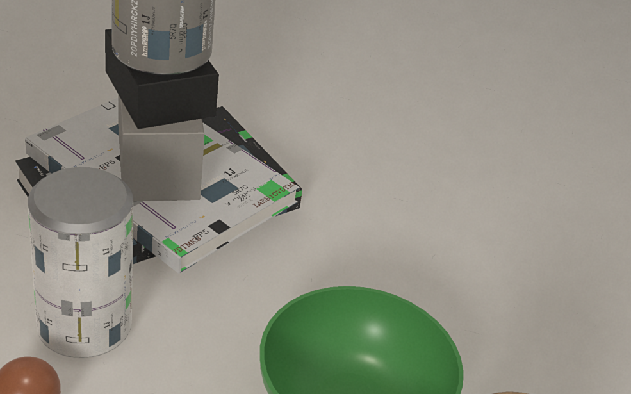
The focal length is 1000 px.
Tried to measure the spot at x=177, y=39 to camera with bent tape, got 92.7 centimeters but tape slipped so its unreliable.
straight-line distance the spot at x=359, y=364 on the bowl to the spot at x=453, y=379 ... 7.6 centimeters
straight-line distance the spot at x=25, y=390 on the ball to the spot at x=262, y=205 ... 24.4 centimeters
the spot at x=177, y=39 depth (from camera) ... 70.2 centimeters
